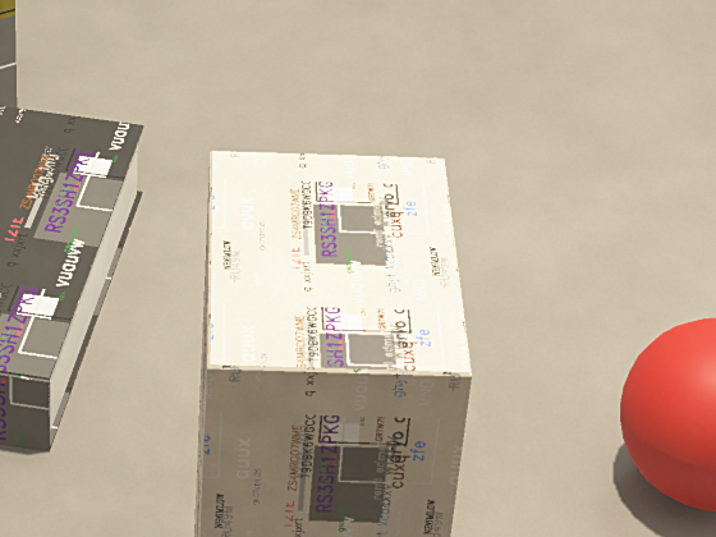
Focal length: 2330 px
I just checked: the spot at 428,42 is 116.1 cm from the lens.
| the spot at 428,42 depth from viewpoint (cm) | 116.1 |
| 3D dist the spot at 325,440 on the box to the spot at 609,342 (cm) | 31.7 |
